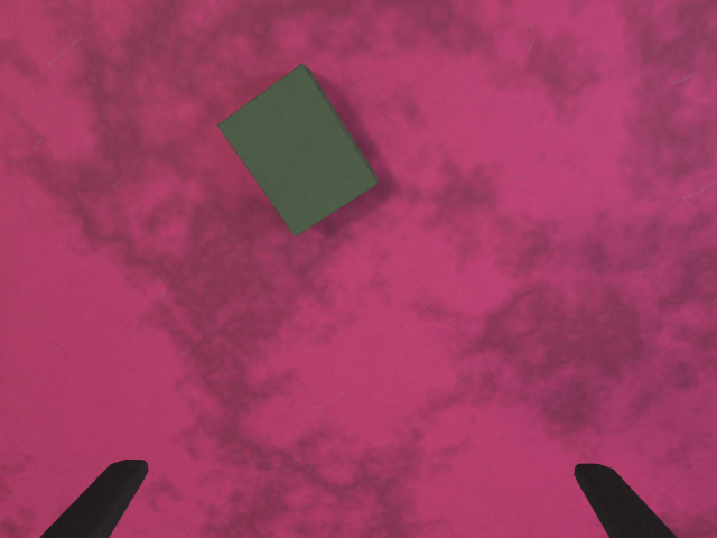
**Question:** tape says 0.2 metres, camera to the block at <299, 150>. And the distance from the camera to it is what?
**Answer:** 0.2 metres

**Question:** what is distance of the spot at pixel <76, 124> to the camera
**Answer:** 0.229 metres

